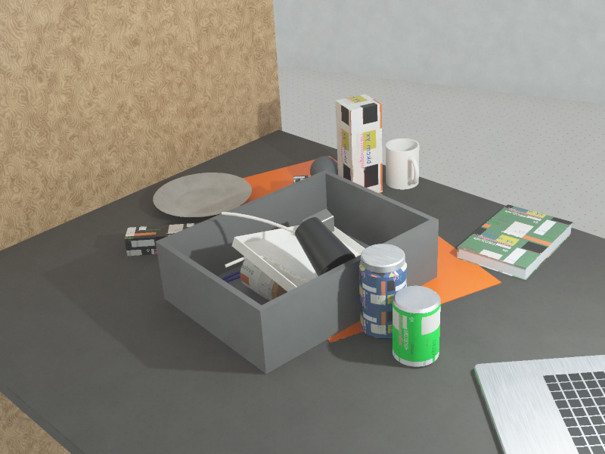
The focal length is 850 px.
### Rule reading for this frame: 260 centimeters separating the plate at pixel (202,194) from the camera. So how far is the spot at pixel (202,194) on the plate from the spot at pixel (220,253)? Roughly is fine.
A straight line from the spot at pixel (202,194) on the plate to the spot at pixel (220,253) would be 48 centimeters long.

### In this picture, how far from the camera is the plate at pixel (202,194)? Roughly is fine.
The plate at pixel (202,194) has a depth from the camera of 260 centimeters.

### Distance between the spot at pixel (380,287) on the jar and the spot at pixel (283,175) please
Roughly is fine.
In the real scene, the spot at pixel (380,287) on the jar and the spot at pixel (283,175) are separated by 94 centimeters, point to point.

